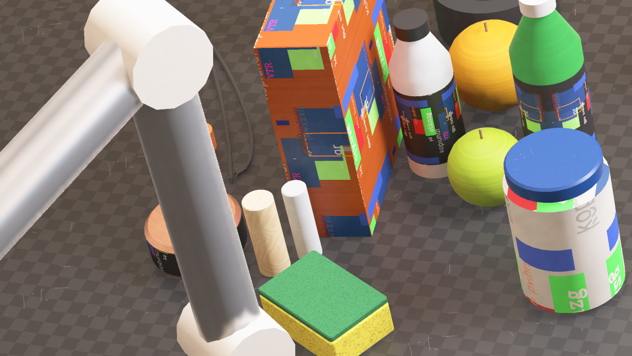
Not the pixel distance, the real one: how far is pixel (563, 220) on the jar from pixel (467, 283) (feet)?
0.5ft
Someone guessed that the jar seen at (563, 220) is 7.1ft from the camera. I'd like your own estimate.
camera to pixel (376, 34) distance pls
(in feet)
7.5ft
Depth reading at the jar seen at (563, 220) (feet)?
6.8ft
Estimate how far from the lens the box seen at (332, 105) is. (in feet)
7.1ft
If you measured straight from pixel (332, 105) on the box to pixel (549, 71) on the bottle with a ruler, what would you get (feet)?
0.6ft
